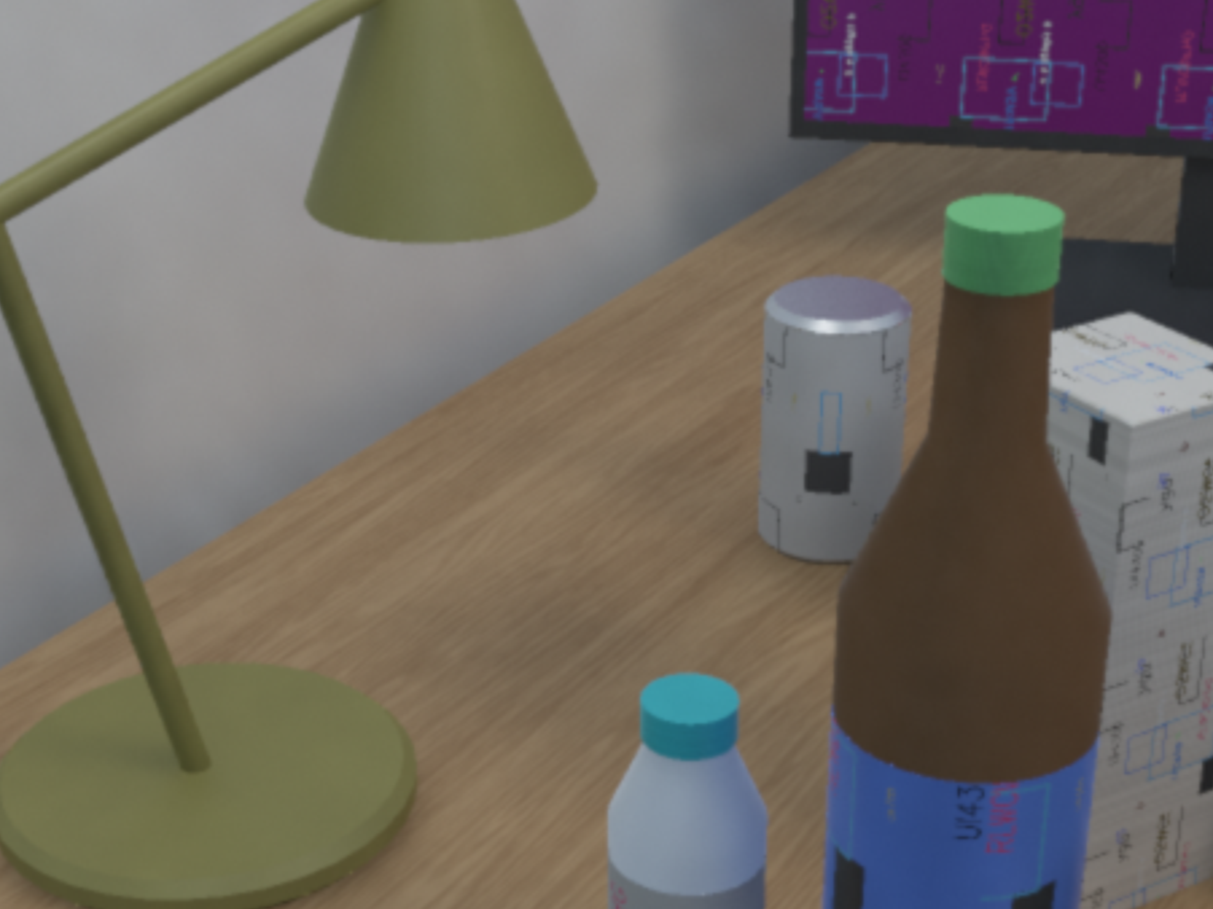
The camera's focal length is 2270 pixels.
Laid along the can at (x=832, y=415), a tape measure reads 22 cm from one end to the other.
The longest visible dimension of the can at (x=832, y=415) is 22 cm.
